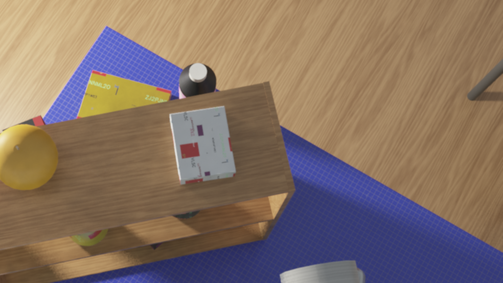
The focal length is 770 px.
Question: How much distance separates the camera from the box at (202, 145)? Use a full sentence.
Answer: The z-distance from the camera to the box at (202, 145) is 39.8 in.

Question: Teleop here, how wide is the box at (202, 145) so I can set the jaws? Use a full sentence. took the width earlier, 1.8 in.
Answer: Width-wise, the box at (202, 145) comes in at 1.8 in.

